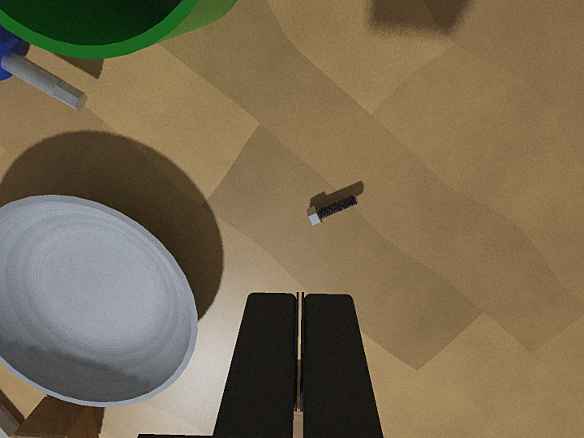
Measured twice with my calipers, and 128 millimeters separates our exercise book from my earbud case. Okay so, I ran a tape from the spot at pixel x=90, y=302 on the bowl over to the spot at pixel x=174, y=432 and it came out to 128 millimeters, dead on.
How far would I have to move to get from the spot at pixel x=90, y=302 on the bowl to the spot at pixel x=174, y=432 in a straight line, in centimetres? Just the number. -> 12.8
